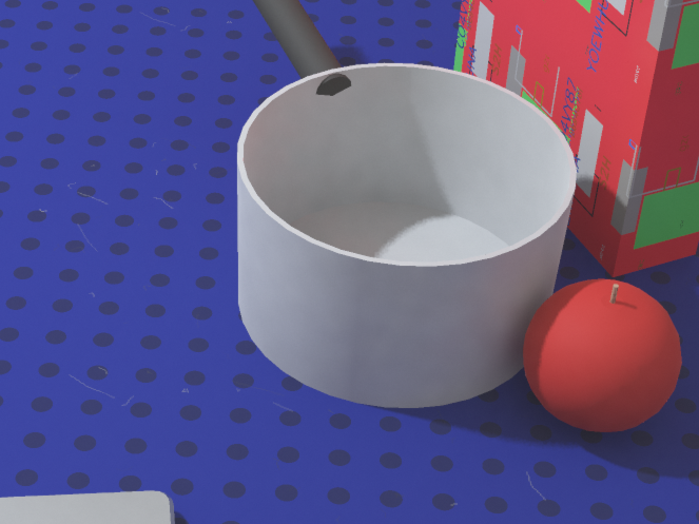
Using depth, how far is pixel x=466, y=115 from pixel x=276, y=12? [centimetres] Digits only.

12

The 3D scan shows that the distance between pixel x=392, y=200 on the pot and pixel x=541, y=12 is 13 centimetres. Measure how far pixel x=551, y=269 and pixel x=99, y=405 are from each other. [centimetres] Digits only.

22.7

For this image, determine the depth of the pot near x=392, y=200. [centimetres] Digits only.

96.6

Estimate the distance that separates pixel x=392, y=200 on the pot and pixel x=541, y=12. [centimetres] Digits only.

13

